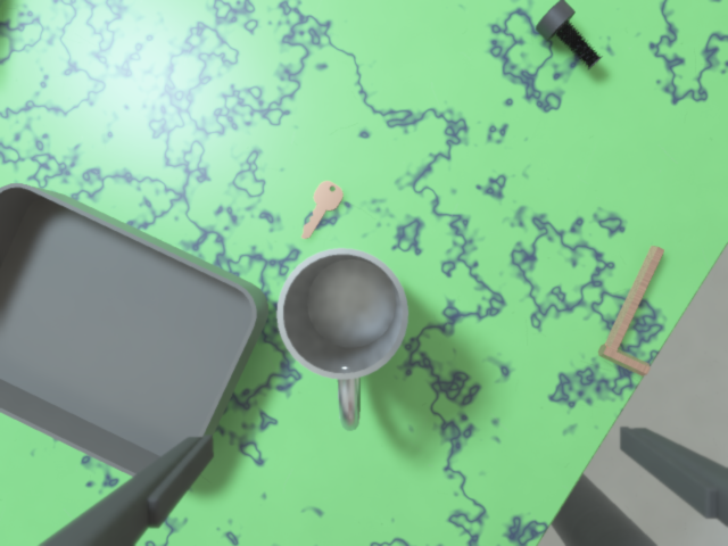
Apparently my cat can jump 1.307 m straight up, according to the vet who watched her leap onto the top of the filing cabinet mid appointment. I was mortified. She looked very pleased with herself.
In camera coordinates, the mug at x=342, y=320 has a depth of 0.333 m.
